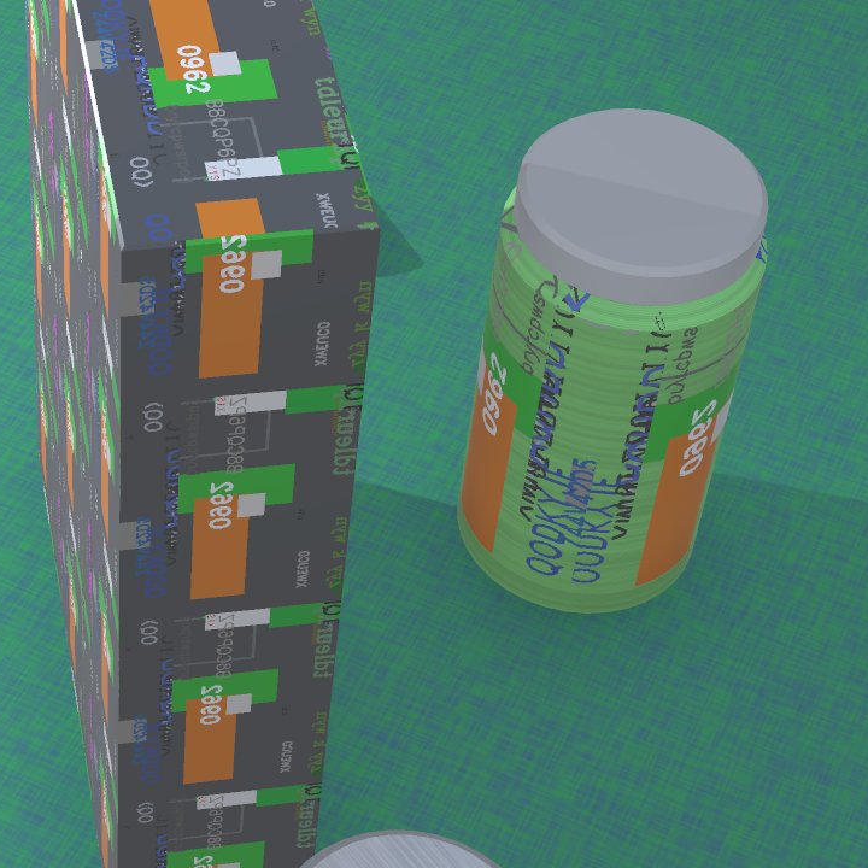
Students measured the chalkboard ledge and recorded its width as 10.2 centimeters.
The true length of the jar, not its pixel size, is 16.3 centimeters.
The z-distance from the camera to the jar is 73.9 centimeters.
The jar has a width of 7.5 centimeters.
